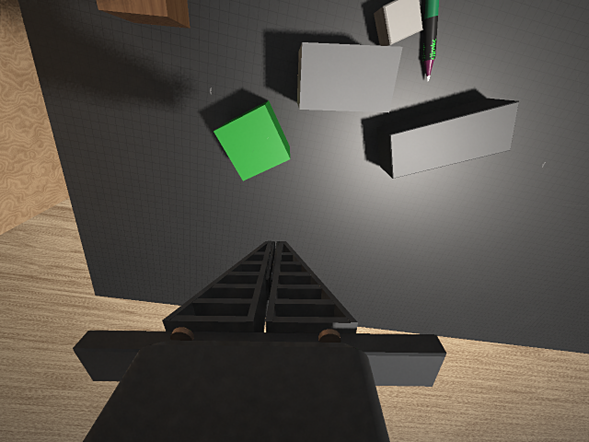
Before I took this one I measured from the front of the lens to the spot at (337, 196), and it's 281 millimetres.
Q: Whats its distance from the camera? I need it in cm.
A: 28.1cm.
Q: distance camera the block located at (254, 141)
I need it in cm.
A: 20.4cm.
